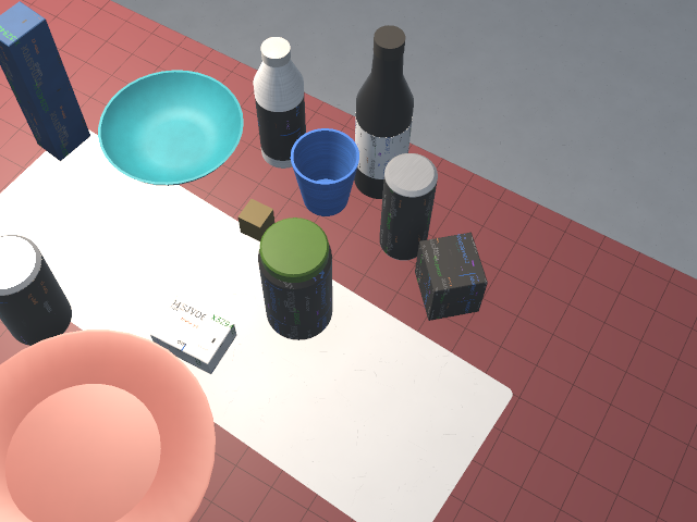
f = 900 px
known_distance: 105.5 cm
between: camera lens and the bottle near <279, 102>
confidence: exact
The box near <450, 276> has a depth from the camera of 100.7 cm.
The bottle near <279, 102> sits 105.5 cm from the camera.
